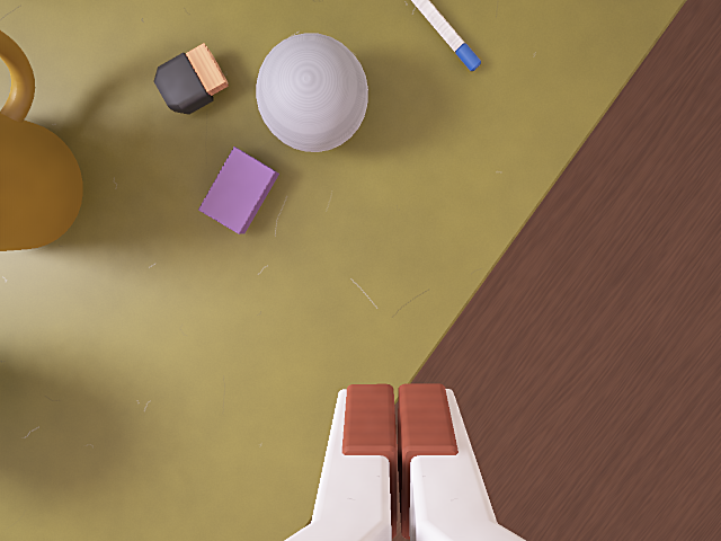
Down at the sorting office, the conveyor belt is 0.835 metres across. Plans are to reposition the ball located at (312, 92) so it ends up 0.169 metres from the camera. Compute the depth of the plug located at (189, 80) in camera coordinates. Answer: 0.257 metres
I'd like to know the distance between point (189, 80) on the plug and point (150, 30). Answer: 0.044 metres
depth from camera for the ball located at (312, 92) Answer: 0.22 metres
